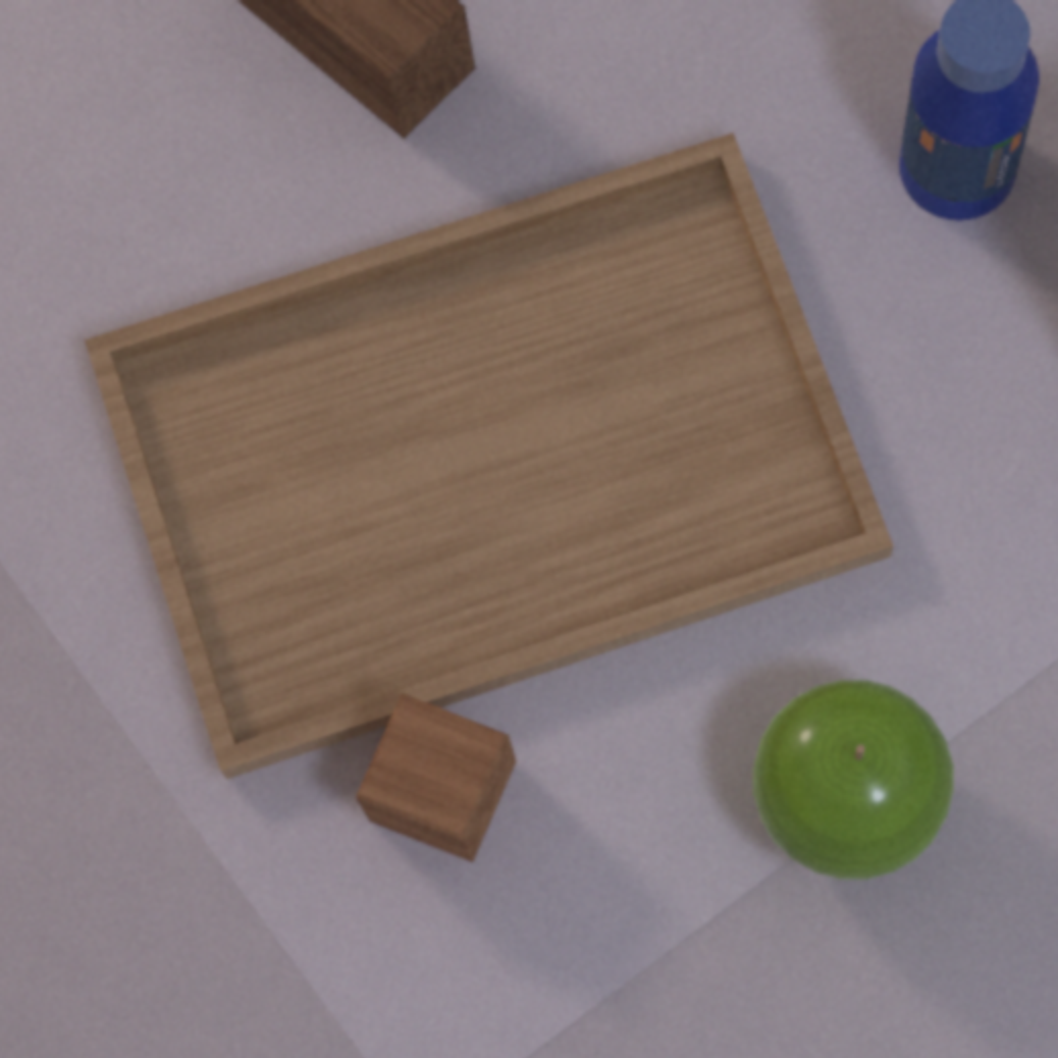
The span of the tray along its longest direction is 25 cm.
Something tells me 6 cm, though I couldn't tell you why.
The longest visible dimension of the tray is 25 cm.
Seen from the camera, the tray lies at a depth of 90 cm.
